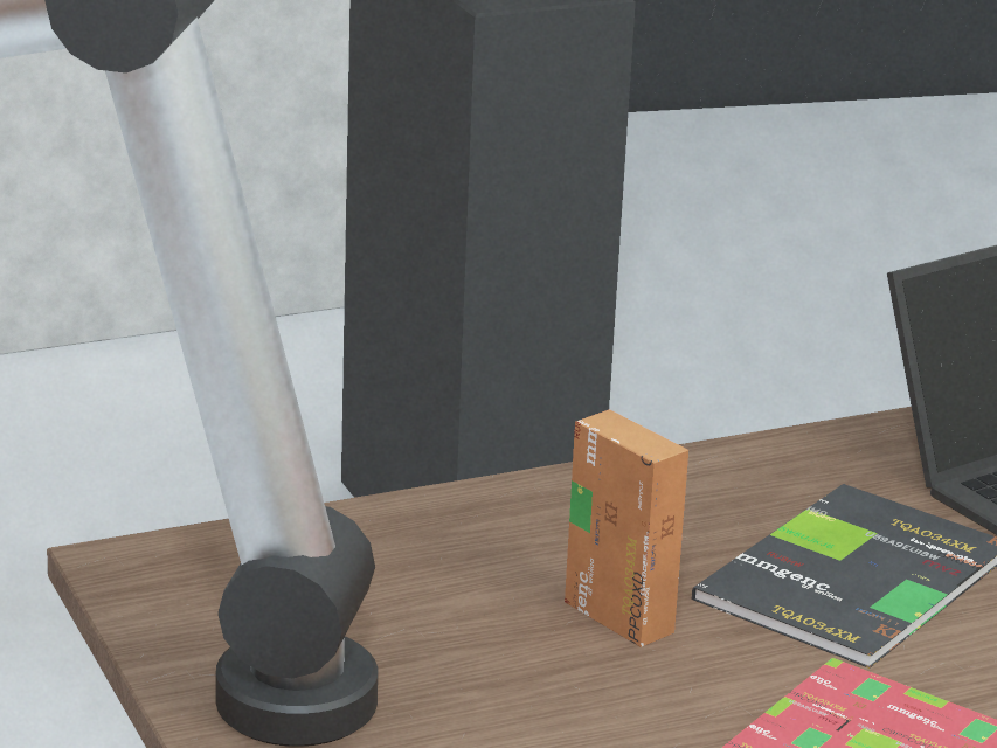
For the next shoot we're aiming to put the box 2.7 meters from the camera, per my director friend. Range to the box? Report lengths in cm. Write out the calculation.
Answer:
True size ≈ 17.2 cm
Edge pixels: (616, 633), (633, 422)
Size in the image = √((633 − 616)² + (633 − 422)²) = 212 px
Focal length ≈ 2750 px
Distance from the camera = focal length × true size / size in the image = 2750 × 17.2 / 212 = 223.1 cm
